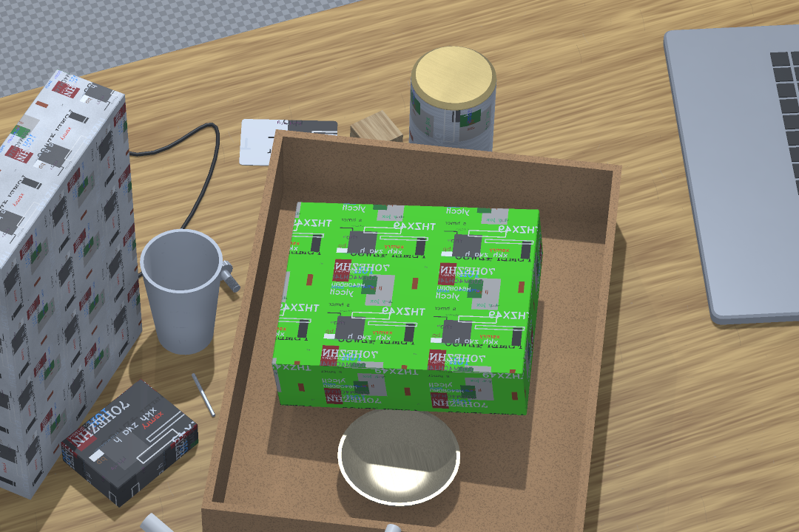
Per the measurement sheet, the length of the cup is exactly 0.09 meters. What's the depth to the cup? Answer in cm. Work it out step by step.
Physical size: about 9.0 cm (your figure)
Edge pixels: (181, 229), (181, 354)
Size in the image = 354 - 229 = 125 px
Focal length: about 3230 px
Depth = focal length * physical size / size in the image = 3230 * 9.0 / 125 = 232.6 cm
